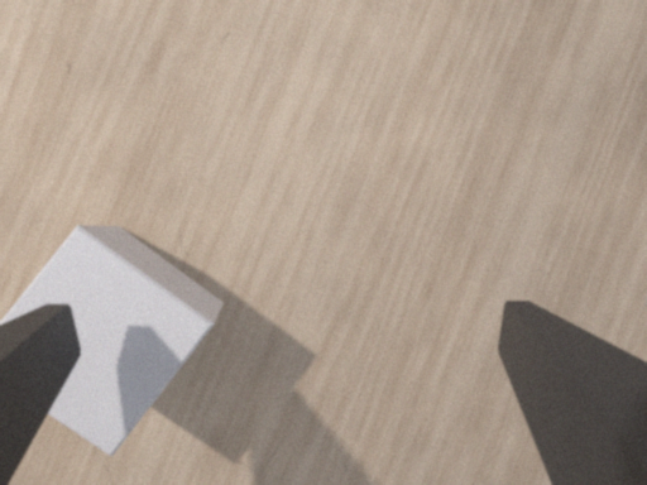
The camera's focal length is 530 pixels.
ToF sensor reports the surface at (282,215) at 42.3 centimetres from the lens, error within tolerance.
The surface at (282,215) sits 42.3 centimetres from the camera.
